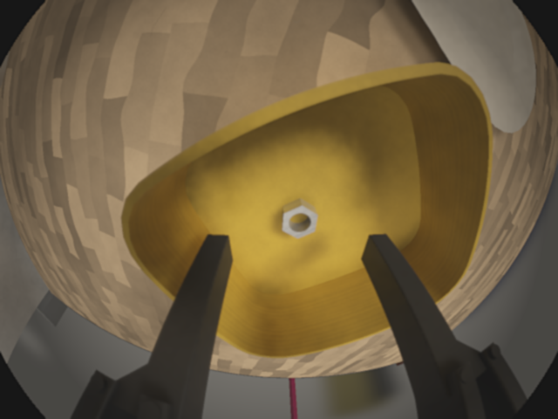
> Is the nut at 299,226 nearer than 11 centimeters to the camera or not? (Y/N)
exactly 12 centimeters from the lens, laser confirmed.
N
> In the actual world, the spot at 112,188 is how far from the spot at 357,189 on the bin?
17.7 centimeters
